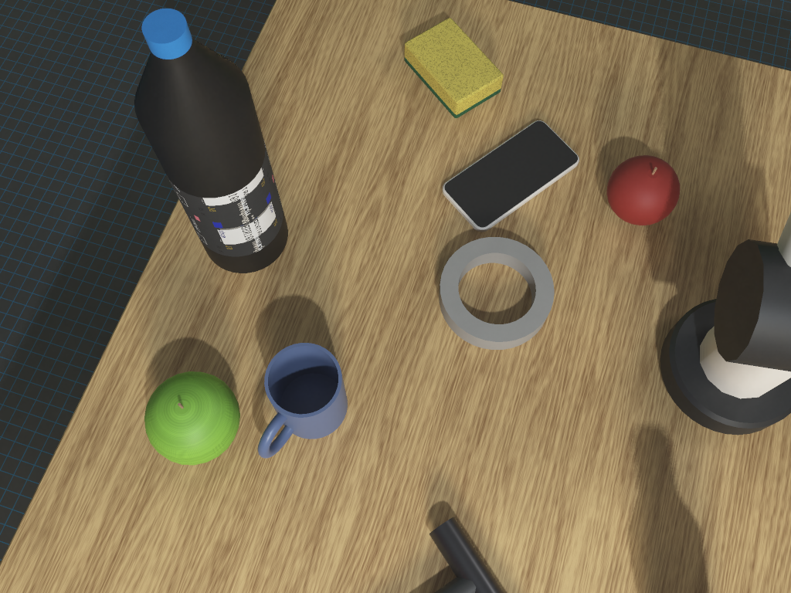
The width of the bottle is 85 millimetres.
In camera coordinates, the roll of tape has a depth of 783 millimetres.
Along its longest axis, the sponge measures 104 millimetres.
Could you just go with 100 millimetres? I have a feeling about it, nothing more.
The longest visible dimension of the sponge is 104 millimetres.
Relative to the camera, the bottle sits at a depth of 587 millimetres.
